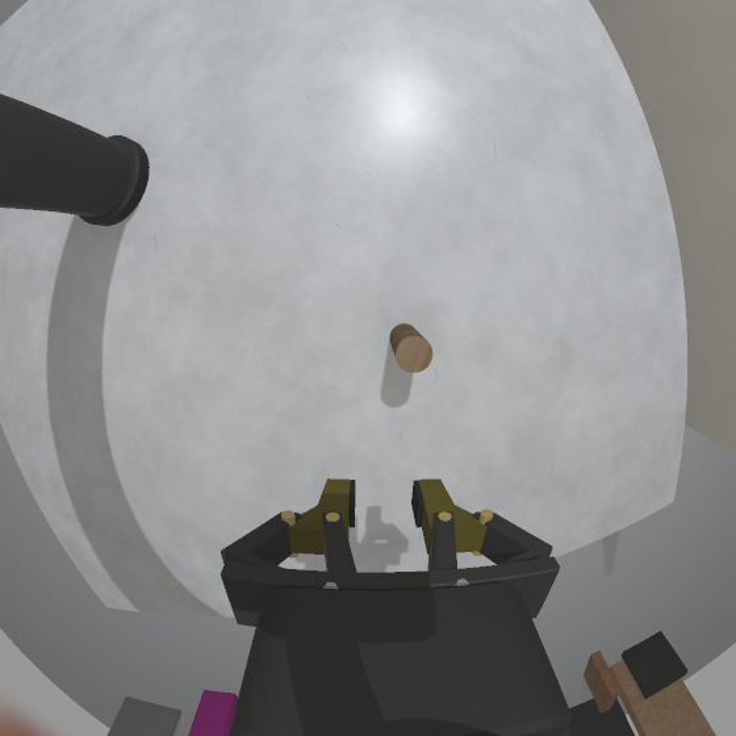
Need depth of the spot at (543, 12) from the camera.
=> 8.5 inches
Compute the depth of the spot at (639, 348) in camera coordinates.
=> 11.8 inches
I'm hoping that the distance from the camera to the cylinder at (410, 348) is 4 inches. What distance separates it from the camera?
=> 9.1 inches
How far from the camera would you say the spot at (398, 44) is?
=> 9.3 inches
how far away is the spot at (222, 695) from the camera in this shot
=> 54.6 inches
